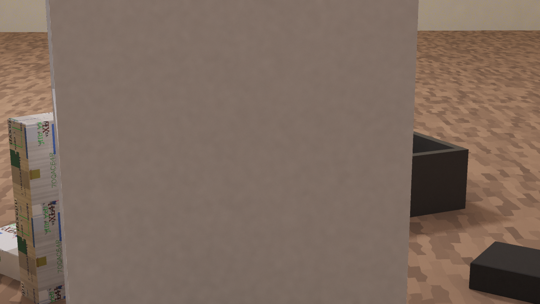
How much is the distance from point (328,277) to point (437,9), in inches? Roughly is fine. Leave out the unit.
121
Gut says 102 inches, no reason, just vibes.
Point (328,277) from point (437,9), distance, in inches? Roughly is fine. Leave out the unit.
121
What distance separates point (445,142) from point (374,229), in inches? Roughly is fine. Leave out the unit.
24
